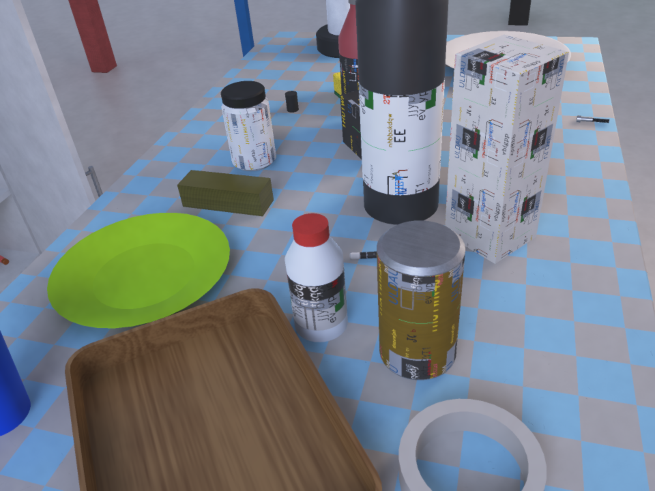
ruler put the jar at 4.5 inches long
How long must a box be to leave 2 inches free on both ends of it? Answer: Going by the figure you gave, it's 8.5 inches.
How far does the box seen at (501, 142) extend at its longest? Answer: 8.3 inches.
